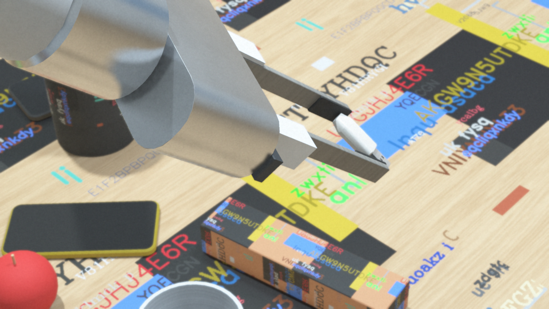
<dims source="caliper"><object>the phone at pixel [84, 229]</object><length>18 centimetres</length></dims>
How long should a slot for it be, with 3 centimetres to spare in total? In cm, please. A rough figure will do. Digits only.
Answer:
21
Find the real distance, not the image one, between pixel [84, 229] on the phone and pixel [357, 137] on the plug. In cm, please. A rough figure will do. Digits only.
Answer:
61
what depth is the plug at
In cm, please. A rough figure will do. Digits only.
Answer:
64
